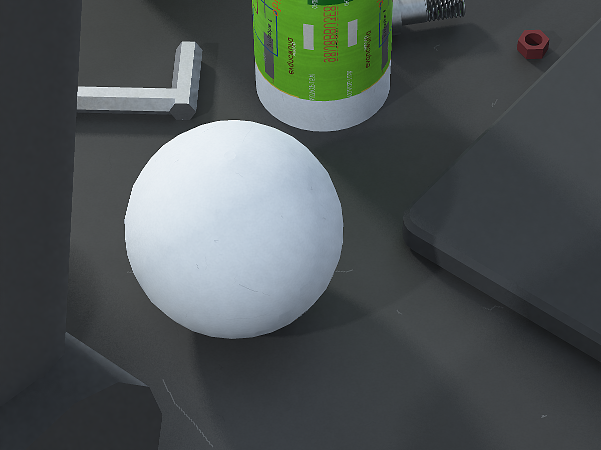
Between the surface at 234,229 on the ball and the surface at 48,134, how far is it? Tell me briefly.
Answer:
236mm or so.
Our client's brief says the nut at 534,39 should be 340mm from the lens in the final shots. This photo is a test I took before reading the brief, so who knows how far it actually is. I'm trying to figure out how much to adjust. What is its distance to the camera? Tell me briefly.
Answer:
Maybe 718mm.
